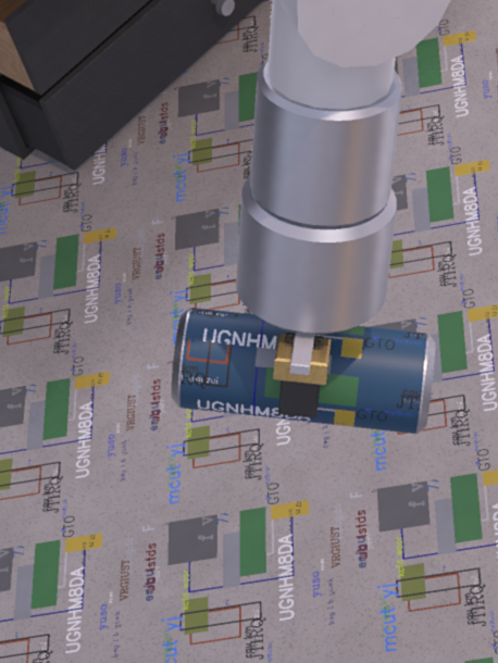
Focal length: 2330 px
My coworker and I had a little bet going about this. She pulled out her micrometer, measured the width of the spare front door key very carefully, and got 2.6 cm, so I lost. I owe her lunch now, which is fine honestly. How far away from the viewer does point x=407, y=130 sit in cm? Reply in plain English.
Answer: The camera sees point x=407, y=130 at a depth of 297 cm.
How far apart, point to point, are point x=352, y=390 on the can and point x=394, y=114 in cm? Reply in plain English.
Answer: The direct distance between point x=352, y=390 on the can and point x=394, y=114 works out to 16.1 cm.
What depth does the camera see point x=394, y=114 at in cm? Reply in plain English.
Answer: The distance from the camera to point x=394, y=114 is 111 cm.
